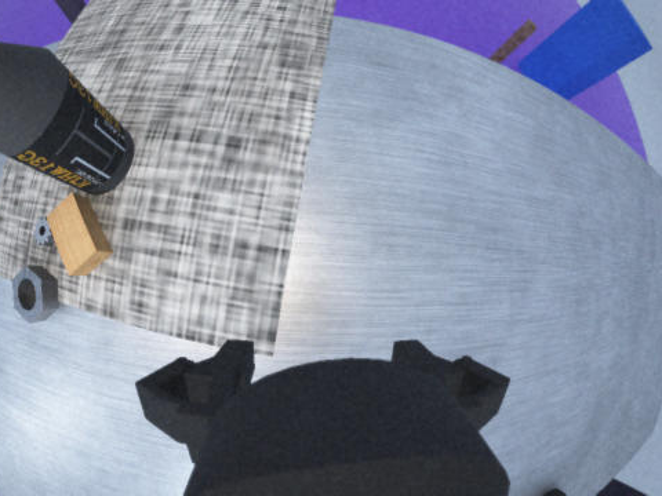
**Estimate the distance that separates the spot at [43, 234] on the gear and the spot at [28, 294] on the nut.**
roughly 5.1 cm

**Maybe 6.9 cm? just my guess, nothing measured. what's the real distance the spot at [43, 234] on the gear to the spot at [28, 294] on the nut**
roughly 5.1 cm

